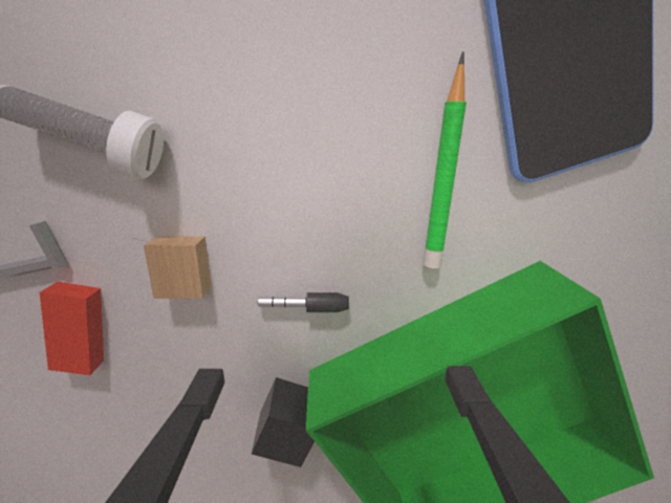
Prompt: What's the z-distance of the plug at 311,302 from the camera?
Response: Approximately 204 mm.

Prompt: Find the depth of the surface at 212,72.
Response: 170 mm, roughly.

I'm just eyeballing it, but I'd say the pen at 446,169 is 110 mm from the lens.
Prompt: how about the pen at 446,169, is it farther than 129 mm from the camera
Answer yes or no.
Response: yes

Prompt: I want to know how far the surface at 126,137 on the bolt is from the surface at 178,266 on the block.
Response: Just about 70 mm.

